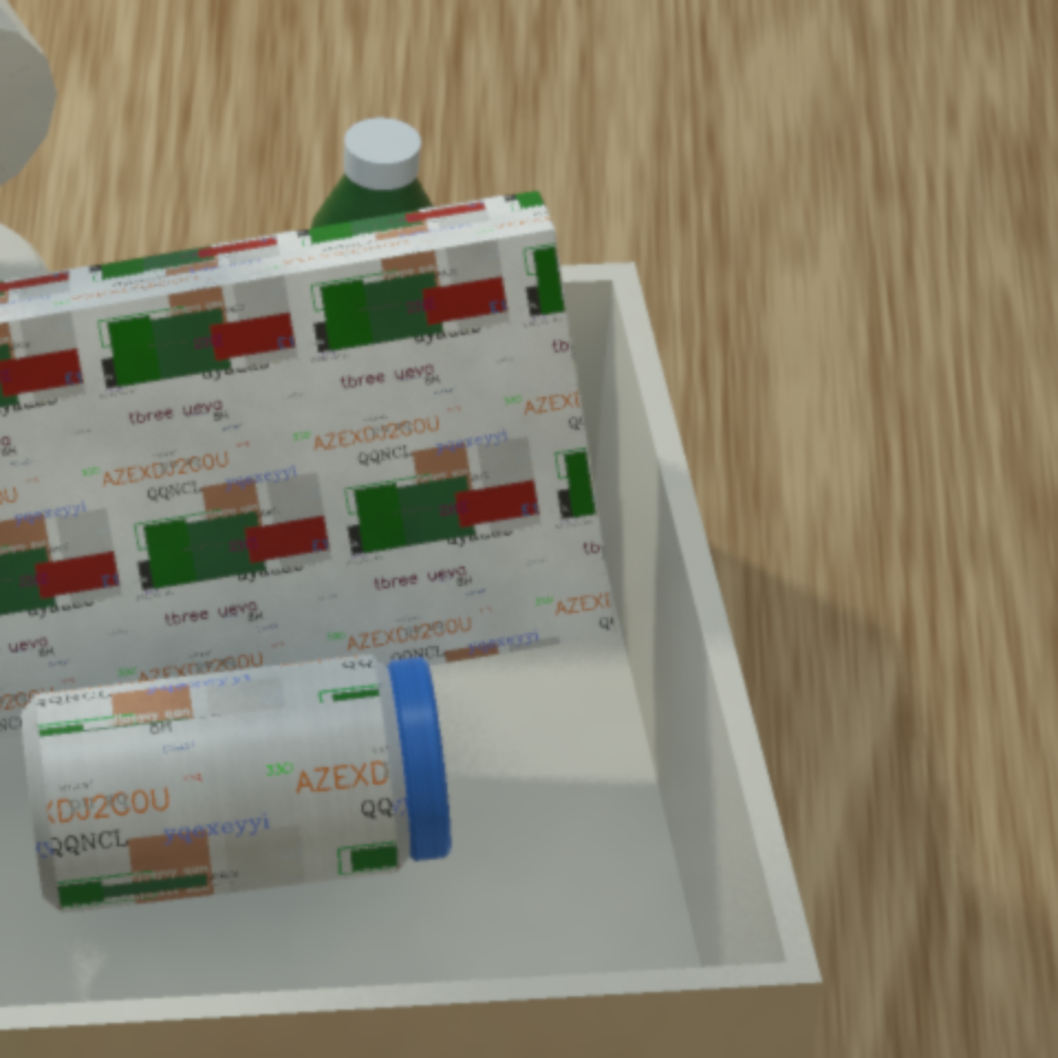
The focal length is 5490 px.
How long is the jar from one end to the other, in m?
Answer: Roughly 0.15 m.
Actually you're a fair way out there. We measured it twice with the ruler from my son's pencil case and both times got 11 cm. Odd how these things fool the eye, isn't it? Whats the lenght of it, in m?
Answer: 0.11 m.
